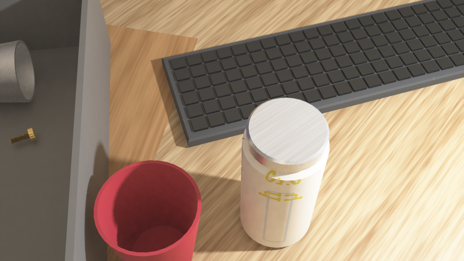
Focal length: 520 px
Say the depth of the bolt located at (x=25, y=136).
0.568 m
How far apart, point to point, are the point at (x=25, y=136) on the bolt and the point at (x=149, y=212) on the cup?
0.178 m
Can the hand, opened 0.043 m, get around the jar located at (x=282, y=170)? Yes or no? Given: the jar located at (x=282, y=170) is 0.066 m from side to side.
No
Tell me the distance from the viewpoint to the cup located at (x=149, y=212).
0.492 m
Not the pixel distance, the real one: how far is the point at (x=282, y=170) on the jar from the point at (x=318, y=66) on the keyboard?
0.259 m
